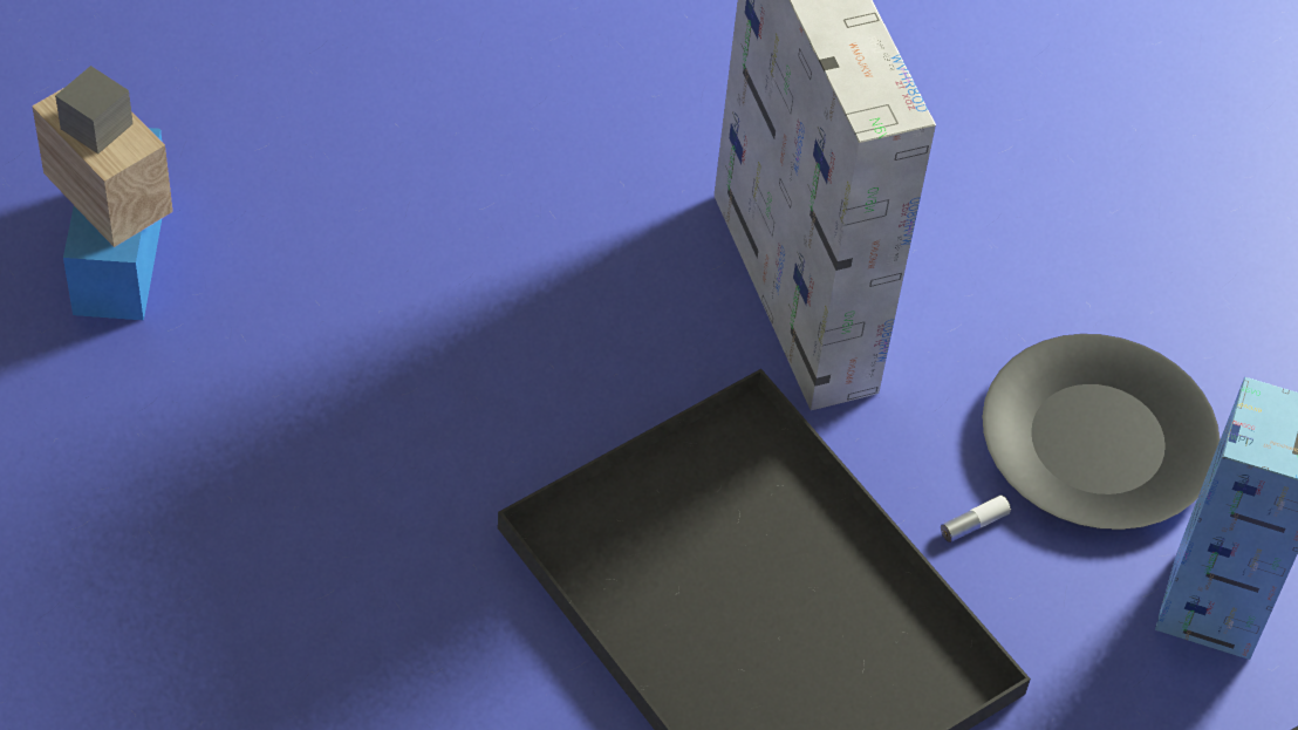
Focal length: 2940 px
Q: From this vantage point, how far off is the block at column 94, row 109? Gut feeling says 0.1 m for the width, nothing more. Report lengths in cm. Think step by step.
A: Real size ≈ 5.1 cm
Edges: (67, 132), (121, 86)
Size in pixels = √((121 − 67)² + (132 − 86)²) = 71 px
Depth = focal length × real size / size in pixels = 2940 × 5.1 / 71 = 211.2 cm
